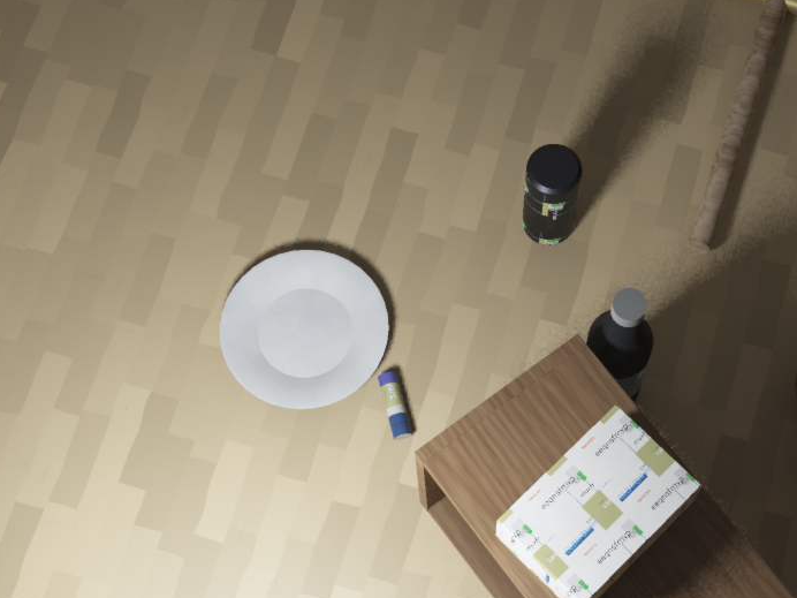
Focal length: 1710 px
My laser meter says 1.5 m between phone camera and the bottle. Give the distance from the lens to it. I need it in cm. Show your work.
Distance from the camera = 150.0 cm (as stated)
So the depth is 150.0 cm.
